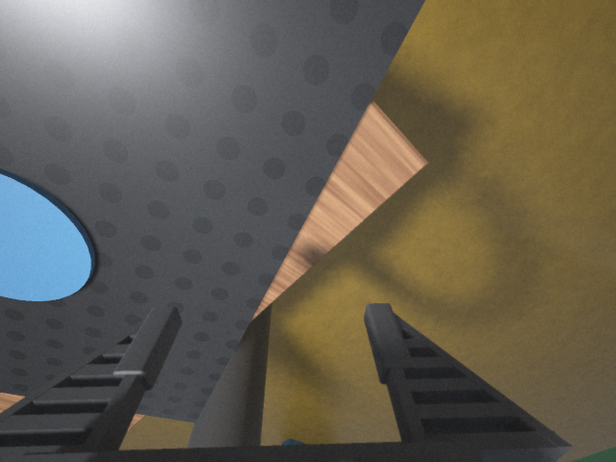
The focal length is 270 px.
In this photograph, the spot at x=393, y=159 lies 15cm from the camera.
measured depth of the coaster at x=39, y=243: 16cm
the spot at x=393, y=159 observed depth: 15cm
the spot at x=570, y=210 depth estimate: 119cm
